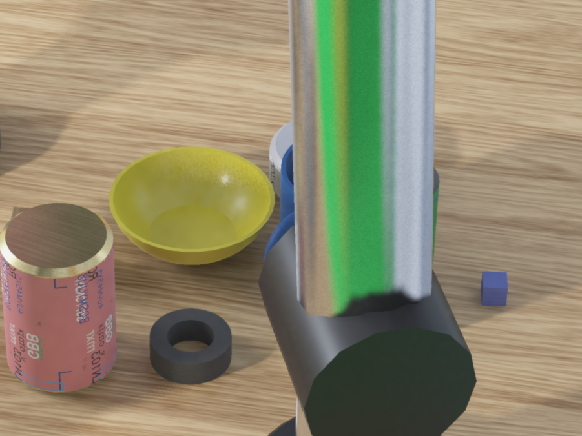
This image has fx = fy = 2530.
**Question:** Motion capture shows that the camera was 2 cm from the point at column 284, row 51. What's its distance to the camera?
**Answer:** I think there's been a mix-up: it looks like 1.99 metres, not 2 cm.

